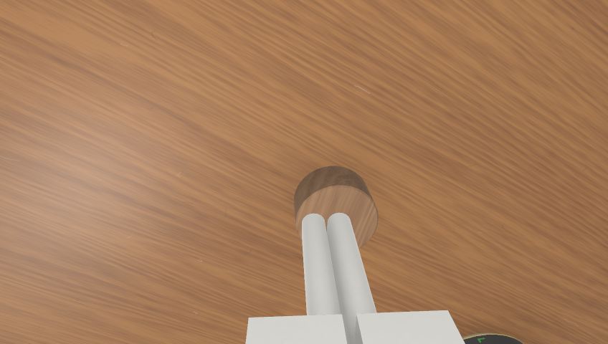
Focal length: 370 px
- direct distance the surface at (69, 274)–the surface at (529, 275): 25.4 cm
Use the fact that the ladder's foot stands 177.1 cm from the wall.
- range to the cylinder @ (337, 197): 16.1 cm
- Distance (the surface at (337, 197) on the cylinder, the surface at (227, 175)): 5.4 cm
